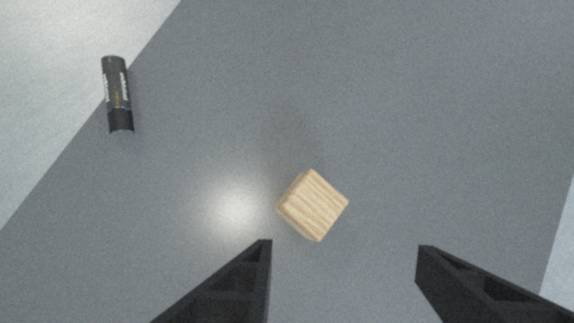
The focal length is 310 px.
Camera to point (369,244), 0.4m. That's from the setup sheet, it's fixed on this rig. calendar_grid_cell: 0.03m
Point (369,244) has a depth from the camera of 0.4m.
